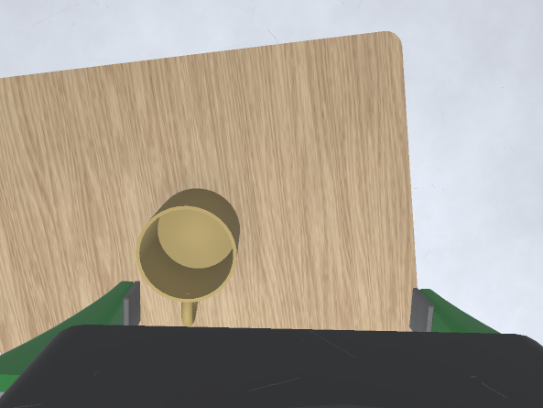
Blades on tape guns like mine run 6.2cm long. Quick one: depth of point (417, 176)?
approx. 48cm
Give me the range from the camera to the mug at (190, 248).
approx. 48.4cm
